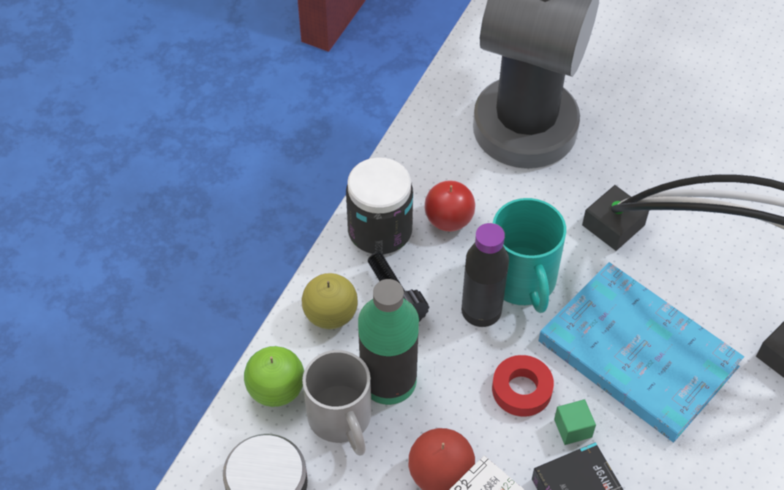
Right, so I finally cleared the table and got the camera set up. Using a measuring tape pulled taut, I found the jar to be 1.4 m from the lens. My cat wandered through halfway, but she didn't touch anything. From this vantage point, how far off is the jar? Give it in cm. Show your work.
Depth ≈ 140.0 cm, as given
Answer: 140.0 cm
